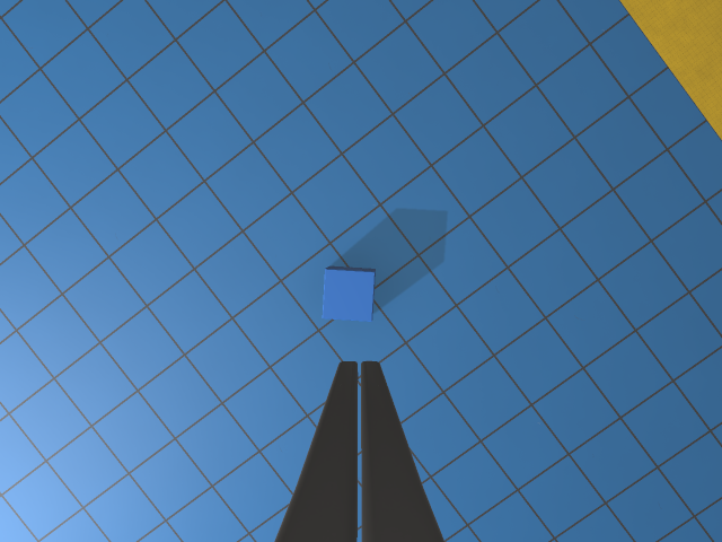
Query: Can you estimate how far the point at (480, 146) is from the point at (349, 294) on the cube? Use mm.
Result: 174 millimetres.
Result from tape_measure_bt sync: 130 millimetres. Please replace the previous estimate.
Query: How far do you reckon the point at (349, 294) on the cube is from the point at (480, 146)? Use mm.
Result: 130 millimetres.
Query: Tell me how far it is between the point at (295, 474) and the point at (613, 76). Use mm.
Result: 338 millimetres.
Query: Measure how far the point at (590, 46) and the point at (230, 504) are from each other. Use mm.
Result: 389 millimetres.
